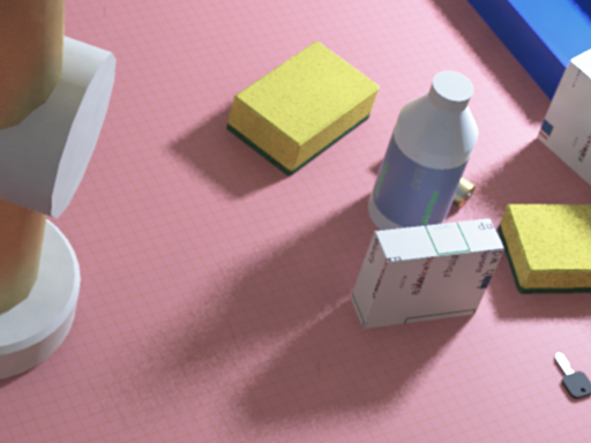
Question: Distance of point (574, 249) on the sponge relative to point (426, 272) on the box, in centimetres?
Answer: 14.7

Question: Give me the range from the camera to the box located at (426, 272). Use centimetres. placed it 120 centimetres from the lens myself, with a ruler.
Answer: 120

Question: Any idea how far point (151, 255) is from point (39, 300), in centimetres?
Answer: 11.4

